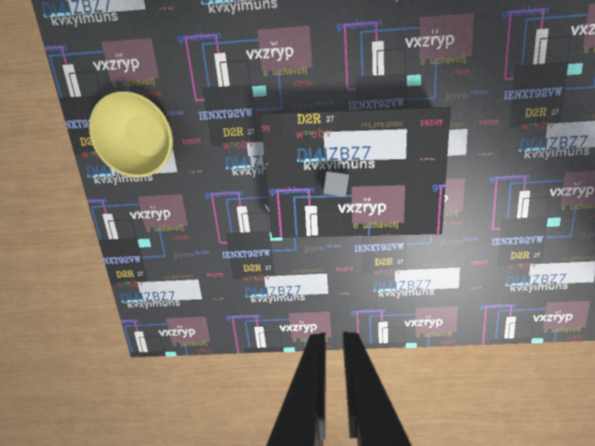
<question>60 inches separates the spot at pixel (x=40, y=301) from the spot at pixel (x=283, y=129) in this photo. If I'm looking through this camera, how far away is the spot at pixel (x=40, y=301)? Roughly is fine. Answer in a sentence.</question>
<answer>Seen from the camera, the spot at pixel (x=40, y=301) lies at a depth of 55 inches.</answer>
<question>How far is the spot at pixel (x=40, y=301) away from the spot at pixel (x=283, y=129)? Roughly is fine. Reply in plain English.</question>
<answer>Straight-line distance, the spot at pixel (x=40, y=301) to the spot at pixel (x=283, y=129): 60 inches.</answer>
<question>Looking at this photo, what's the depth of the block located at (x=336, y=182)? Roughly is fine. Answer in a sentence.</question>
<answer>The depth at the block located at (x=336, y=182) is 12 inches.</answer>
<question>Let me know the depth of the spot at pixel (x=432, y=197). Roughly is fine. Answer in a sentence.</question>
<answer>Relative to the camera, the spot at pixel (x=432, y=197) sits at a depth of 13 inches.</answer>
